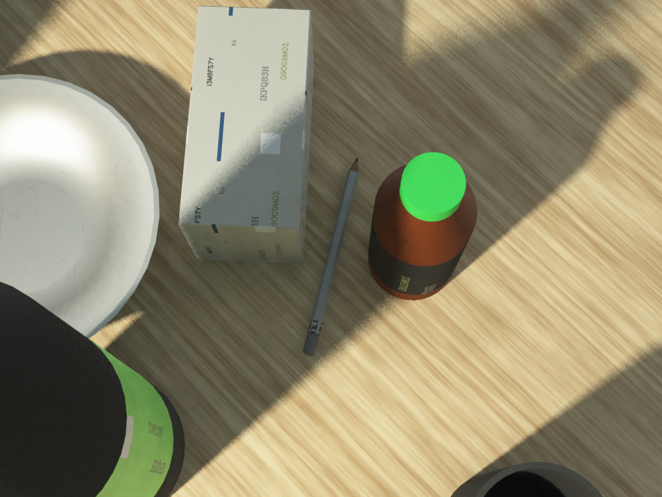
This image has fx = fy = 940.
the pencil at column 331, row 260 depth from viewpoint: 557 millimeters
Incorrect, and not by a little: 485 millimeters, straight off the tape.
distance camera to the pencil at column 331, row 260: 485 millimeters
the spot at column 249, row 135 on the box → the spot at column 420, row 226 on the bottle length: 101 millimeters
